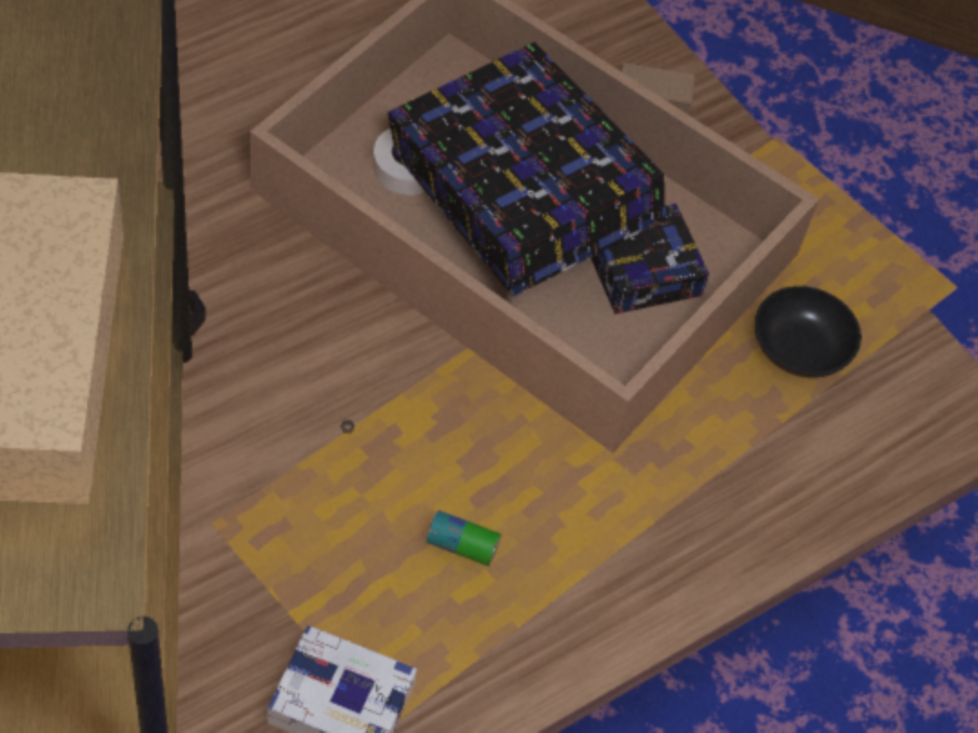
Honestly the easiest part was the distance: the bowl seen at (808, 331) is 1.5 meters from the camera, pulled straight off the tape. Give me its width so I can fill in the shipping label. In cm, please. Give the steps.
Depth ≈ 150.0 cm, as given
Edges: (755, 331), (859, 331)
Apparent size = 859 − 755 = 104 px
Focal length ≈ 1920 px
Real size = depth × apparent size / focal length = 150.0 × 104 / 1920 = 8.1 cm
